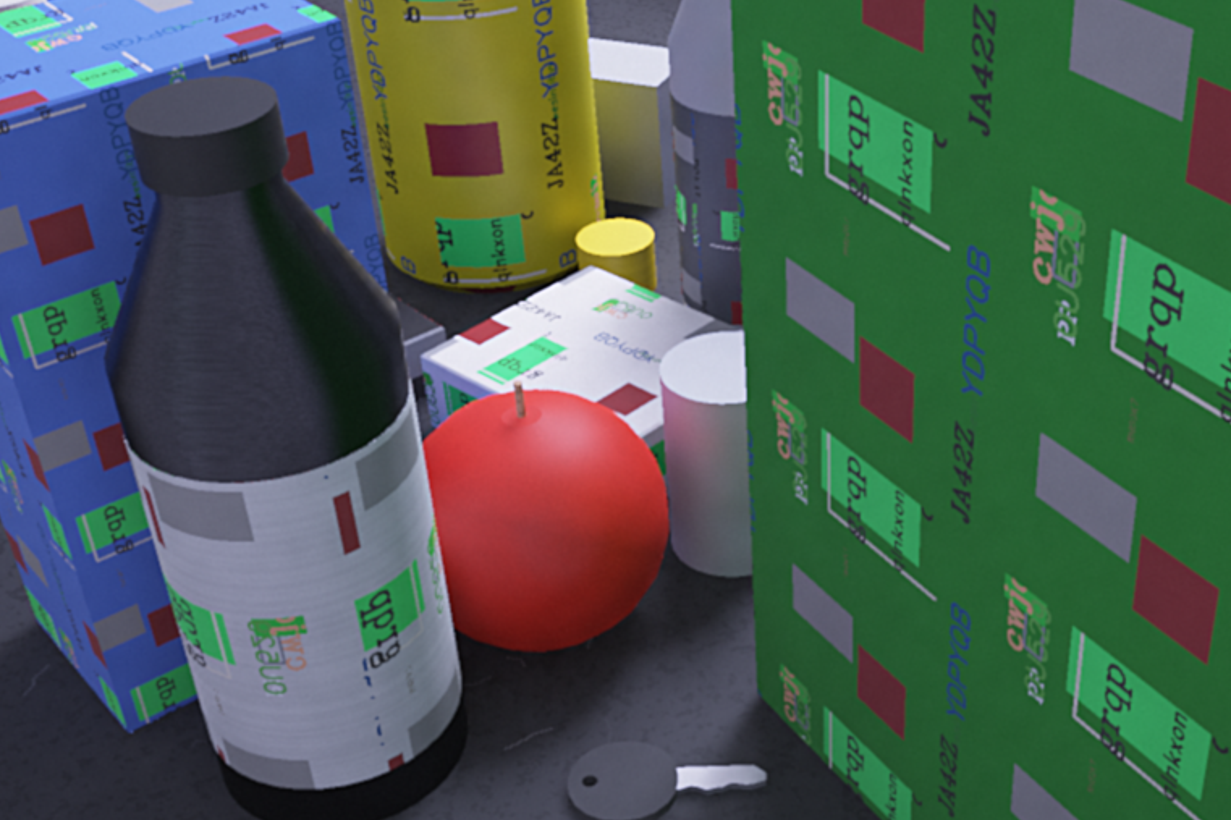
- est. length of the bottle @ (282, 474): 0.18 meters
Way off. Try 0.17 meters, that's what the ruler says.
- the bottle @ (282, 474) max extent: 0.17 meters
